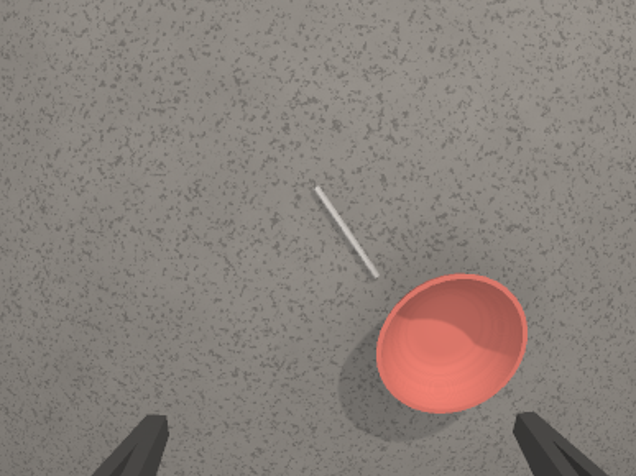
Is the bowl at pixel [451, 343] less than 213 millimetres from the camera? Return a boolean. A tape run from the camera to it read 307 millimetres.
false

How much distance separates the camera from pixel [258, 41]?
263 millimetres

